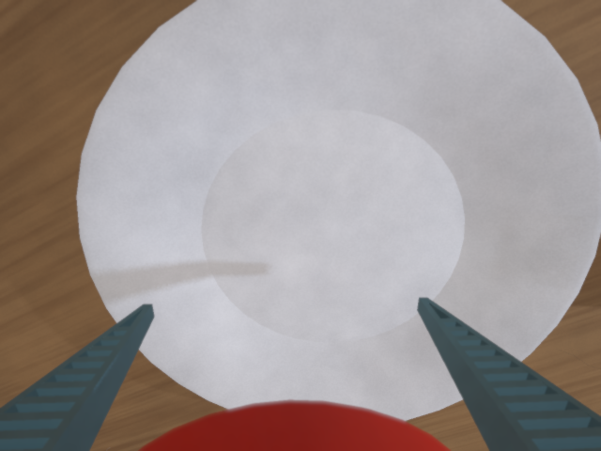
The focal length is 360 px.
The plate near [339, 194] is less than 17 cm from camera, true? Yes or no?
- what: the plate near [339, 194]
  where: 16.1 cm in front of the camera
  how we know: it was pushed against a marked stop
Yes.
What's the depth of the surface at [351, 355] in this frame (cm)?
19.9
